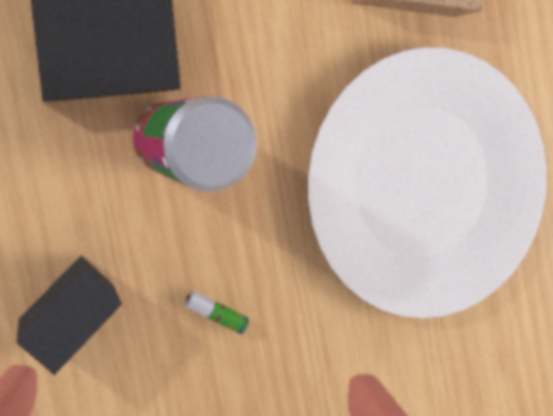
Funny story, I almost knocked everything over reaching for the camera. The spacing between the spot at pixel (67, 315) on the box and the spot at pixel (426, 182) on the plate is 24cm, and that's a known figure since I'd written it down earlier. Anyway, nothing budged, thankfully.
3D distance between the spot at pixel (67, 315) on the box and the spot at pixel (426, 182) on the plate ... 24cm
